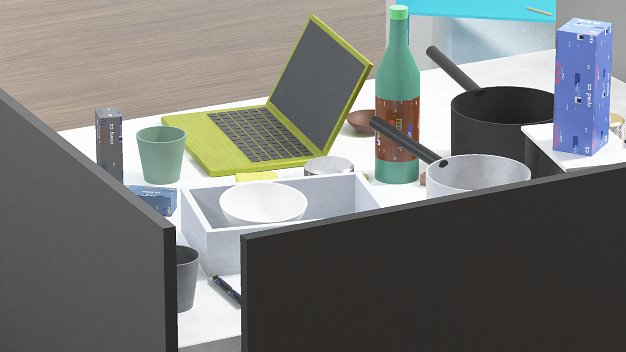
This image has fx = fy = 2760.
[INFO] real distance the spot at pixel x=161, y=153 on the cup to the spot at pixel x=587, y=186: 0.93 m
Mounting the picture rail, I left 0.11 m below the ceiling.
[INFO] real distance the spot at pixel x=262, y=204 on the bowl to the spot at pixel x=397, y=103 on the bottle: 0.33 m
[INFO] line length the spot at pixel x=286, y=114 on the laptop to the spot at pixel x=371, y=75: 2.94 m
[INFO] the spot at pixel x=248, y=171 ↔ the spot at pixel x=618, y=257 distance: 0.88 m
